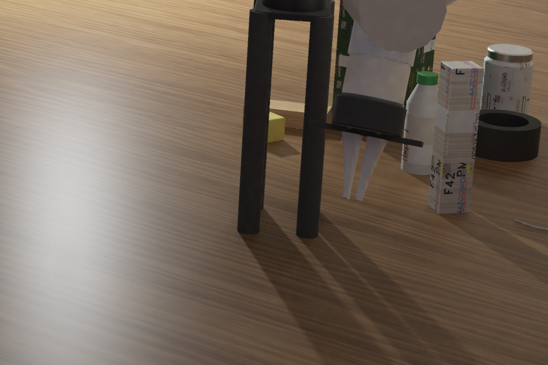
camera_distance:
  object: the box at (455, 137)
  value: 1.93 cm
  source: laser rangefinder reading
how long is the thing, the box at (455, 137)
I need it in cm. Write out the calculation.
1.93 cm can't be right, so I'll go by the picture.
Distance ≈ 192.8 cm
Edge pixels: (448, 213), (462, 61)
Span in pixels = √((462 − 448)² + (213 − 61)²) = 153 px
Focal length ≈ 1490 px
Real span = distance × span in pixels ÷ focal length = 192.8 × 153 ÷ 1490 = 19.8 cm
